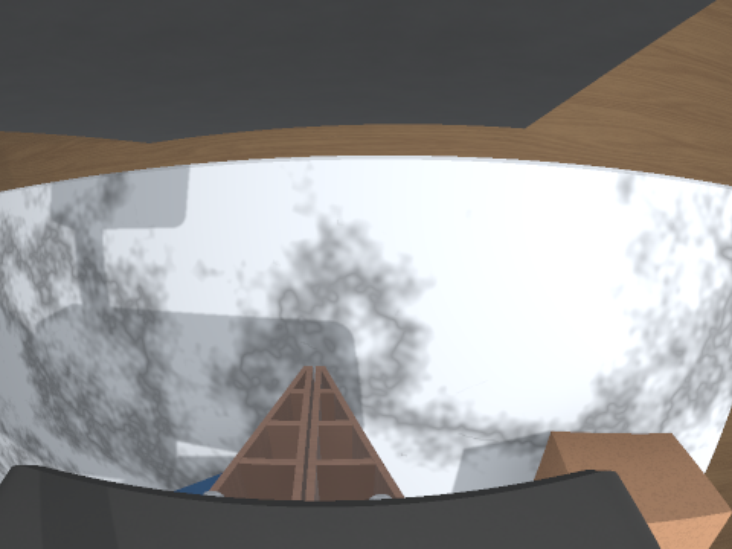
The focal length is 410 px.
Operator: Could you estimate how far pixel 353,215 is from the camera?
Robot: 18.4 centimetres.
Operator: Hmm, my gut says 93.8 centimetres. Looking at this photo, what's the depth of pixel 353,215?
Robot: That's 18.4 centimetres.
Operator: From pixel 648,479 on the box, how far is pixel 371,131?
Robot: Straight line: 85.1 centimetres.
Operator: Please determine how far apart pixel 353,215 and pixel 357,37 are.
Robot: Around 25.9 centimetres, point to point.
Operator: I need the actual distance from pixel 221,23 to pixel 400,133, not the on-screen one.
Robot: It's about 61.6 centimetres.
